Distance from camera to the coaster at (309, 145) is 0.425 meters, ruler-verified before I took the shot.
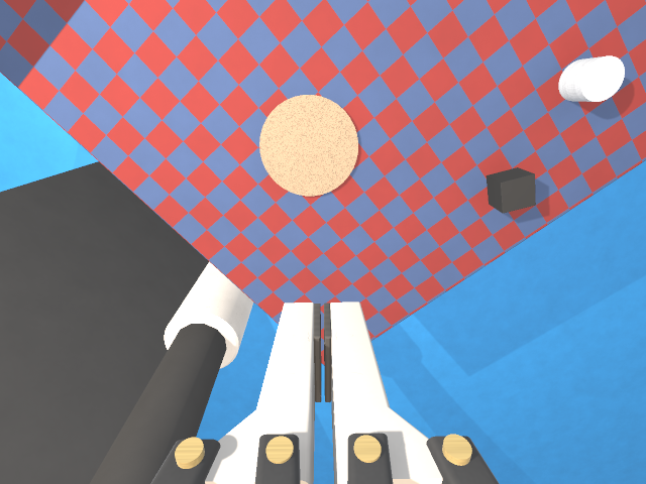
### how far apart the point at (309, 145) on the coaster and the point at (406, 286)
0.248 meters

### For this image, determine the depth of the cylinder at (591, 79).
0.368 meters

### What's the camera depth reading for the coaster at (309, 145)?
0.425 meters

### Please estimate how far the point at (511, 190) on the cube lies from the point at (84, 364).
0.819 meters

